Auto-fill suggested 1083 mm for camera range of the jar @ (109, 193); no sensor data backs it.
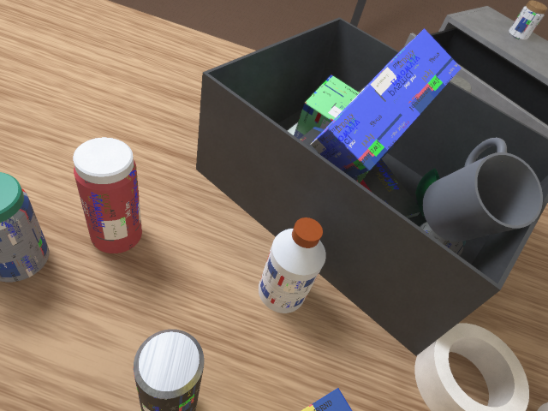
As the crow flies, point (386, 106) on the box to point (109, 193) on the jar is 322 mm.
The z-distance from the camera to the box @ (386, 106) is 474 mm.
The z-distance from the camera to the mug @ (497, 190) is 510 mm.
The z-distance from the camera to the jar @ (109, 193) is 421 mm.
